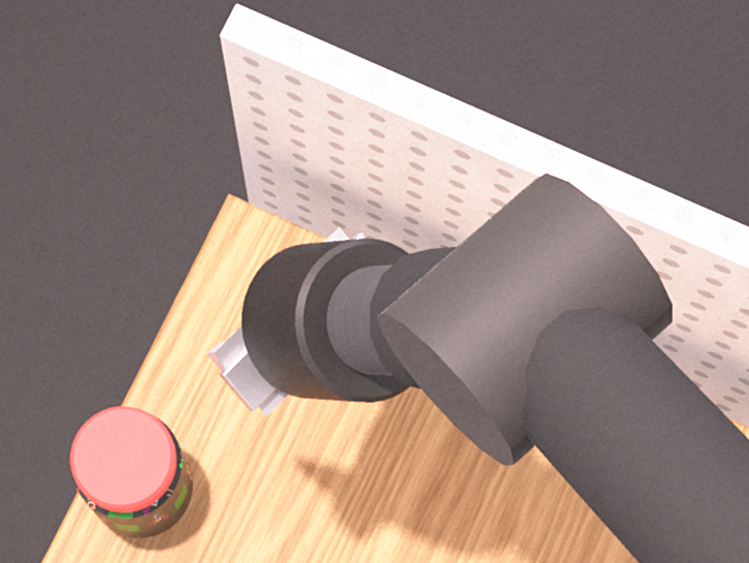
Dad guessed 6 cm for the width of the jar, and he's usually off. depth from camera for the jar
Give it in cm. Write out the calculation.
Real size ≈ 5.8 cm
Edge pixels: (82, 497), (179, 448)
Size in pixels = √((179 − 82)² + (497 − 448)²) = 109 px
Focal length ≈ 1940 px
Depth = focal length × real size / size in pixels = 1940 × 5.8 / 109 = 103.2 cm
